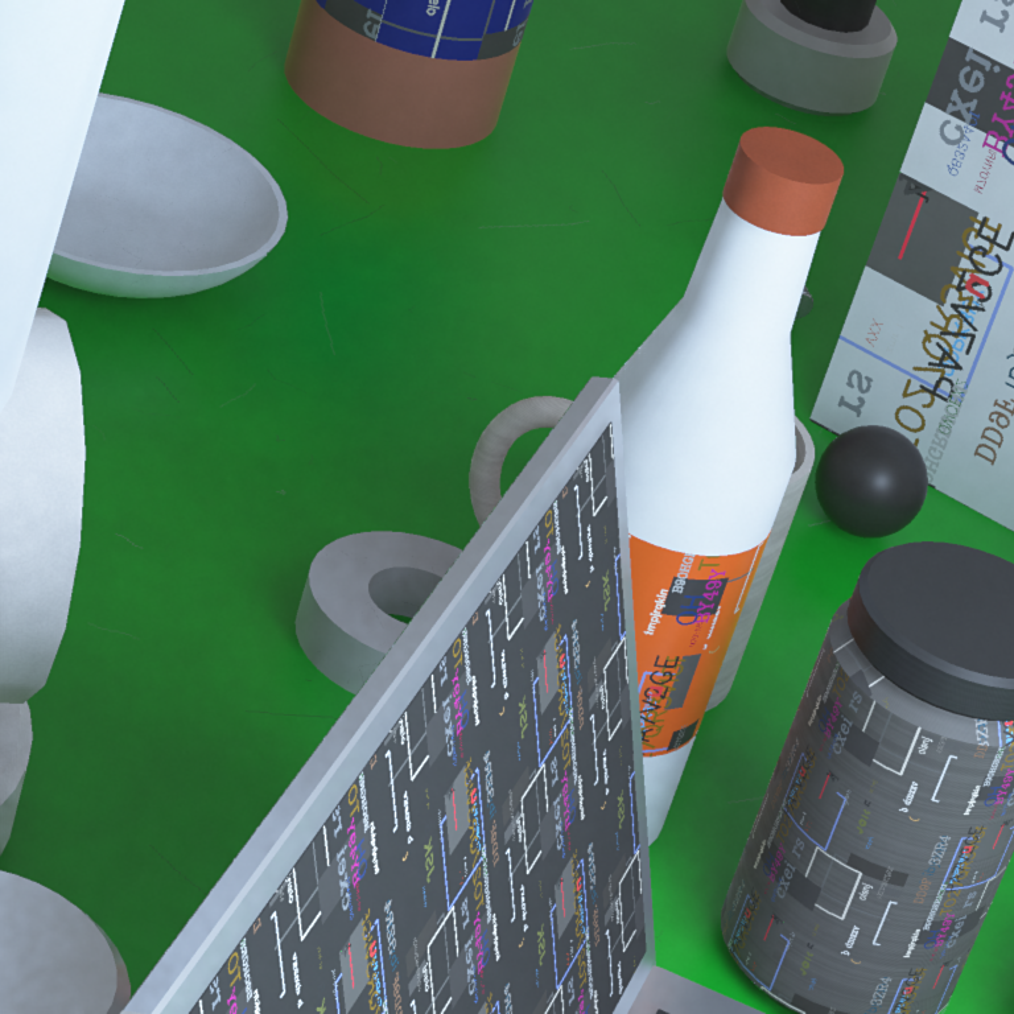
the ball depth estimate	132 centimeters
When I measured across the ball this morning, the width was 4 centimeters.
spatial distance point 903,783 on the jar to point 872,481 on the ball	28 centimeters
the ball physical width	4 centimeters
